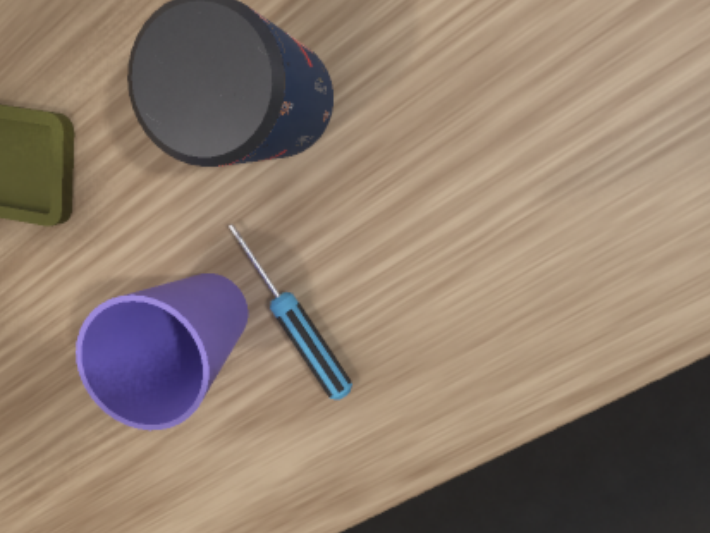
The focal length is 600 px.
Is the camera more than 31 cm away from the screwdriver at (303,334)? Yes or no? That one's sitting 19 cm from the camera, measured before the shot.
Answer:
no
